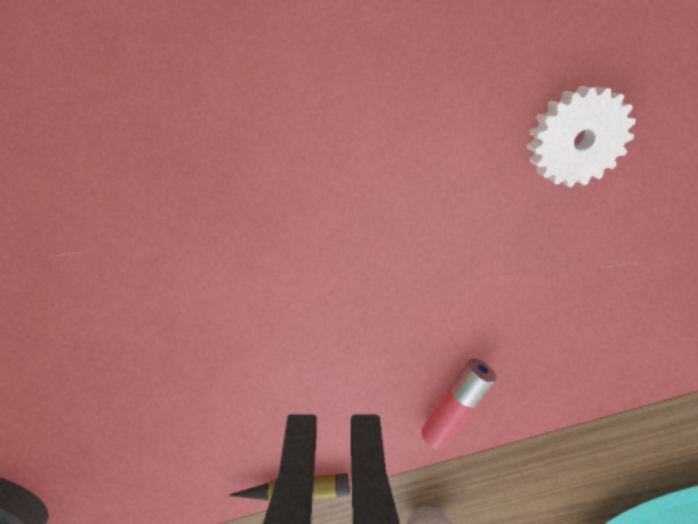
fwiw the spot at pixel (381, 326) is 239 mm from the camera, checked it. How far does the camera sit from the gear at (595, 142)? 175 mm
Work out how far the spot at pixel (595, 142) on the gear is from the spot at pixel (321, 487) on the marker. 299 mm
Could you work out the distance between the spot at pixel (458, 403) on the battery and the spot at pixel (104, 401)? 248 mm
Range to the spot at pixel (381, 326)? 239 mm
